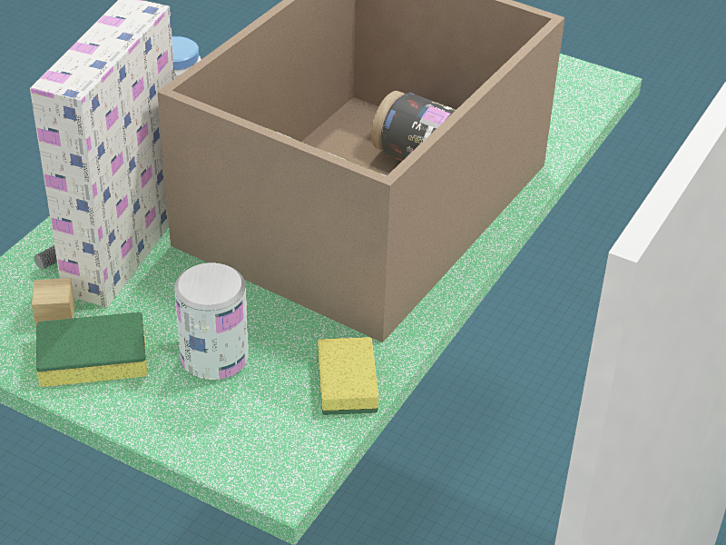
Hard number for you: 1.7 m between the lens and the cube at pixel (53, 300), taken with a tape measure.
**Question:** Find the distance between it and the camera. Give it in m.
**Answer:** It's 1.7 m, as stated.

